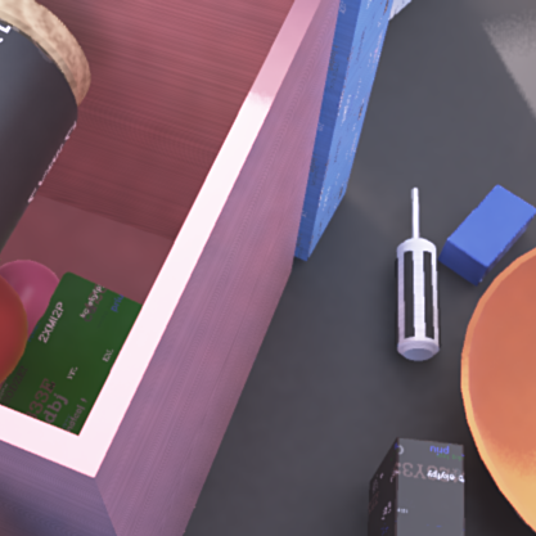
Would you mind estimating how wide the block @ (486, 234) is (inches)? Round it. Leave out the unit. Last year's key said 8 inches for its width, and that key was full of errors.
1
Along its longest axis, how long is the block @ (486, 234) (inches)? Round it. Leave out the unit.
2
